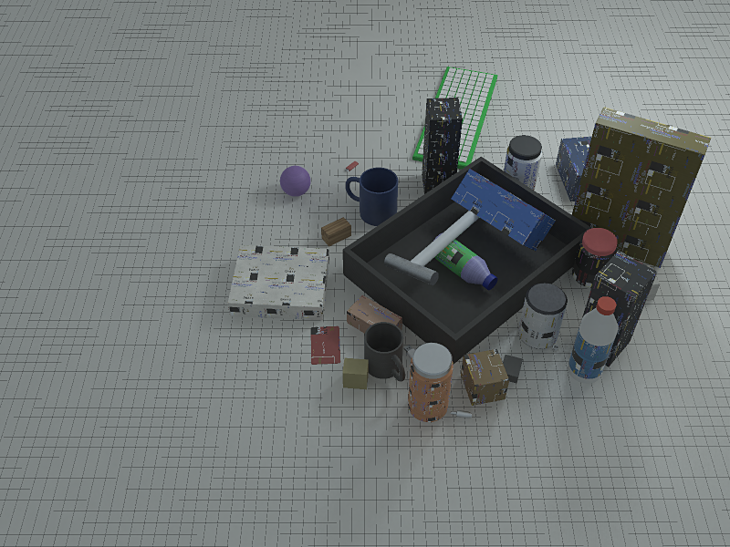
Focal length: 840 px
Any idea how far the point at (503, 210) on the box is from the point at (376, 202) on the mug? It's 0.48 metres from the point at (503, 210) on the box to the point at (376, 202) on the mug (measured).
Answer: 0.48 metres
